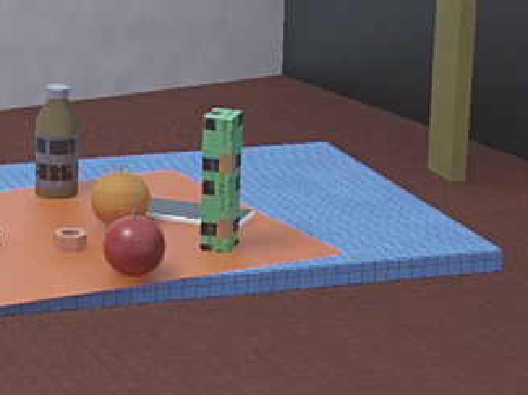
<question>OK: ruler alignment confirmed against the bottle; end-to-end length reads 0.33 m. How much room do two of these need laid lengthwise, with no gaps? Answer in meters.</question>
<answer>0.66 m</answer>
